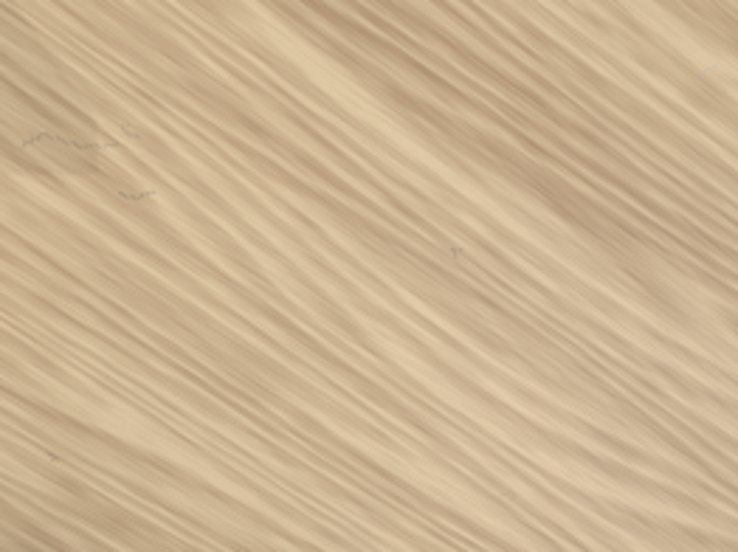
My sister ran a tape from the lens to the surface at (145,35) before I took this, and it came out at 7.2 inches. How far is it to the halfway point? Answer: It works out to 3.6 inches.
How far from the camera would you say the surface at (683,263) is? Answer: The camera is 8.3 inches from the surface at (683,263).
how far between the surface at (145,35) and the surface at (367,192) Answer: Straight line: 2.1 inches.
